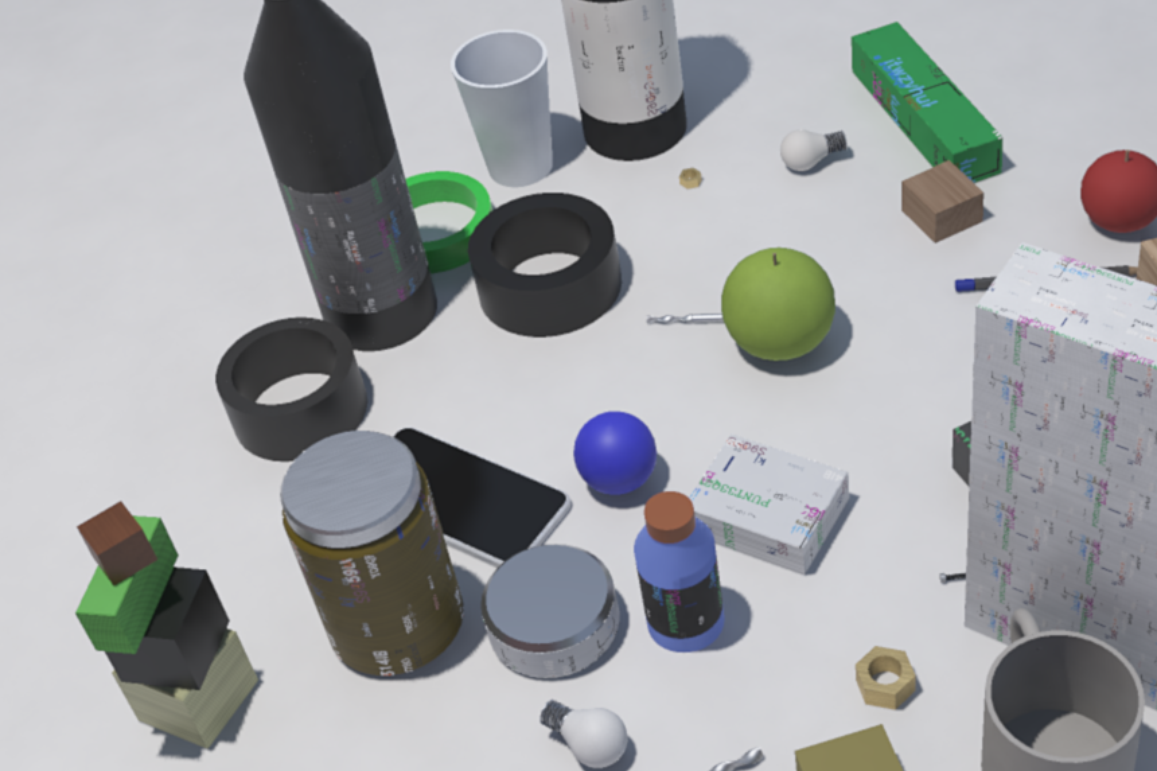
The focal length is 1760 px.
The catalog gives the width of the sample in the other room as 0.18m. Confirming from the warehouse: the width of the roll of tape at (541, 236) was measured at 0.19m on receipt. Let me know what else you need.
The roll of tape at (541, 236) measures 0.19m across.
